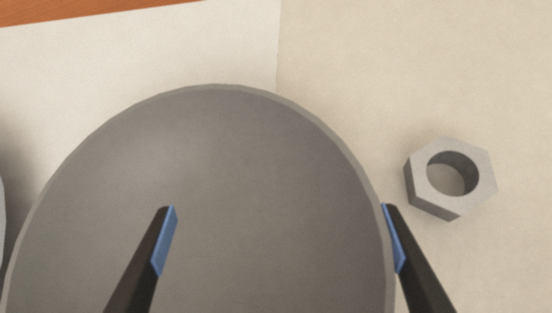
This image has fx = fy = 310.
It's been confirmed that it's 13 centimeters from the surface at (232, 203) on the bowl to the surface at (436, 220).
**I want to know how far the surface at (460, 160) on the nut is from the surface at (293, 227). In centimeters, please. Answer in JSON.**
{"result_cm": 10.9}

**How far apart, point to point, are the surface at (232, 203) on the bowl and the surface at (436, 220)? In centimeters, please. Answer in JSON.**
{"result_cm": 13}

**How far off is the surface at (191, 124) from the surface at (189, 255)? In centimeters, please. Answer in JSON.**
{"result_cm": 8.7}

